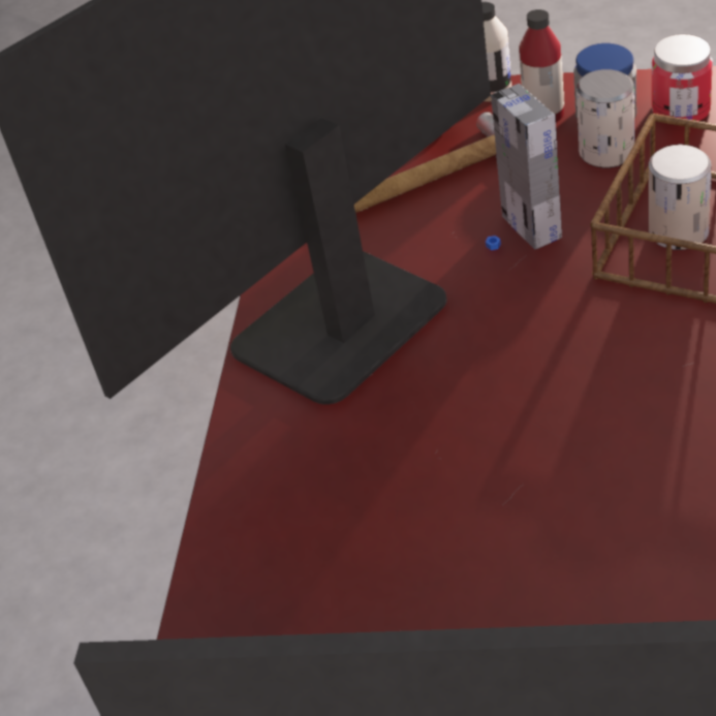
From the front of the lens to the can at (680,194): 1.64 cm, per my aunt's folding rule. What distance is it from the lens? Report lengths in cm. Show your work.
1.64 cm can't be right, so I'll go by the picture.
Physical span ~ 11.0 cm
Edge pixels: (679, 146), (679, 238)
Apparent span = 238 - 146 = 92 px
Focal length ~ 1360 px
Distance from the camera = focal length * physical span / apparent span = 1360 * 11.0 / 92 = 162.6 cm
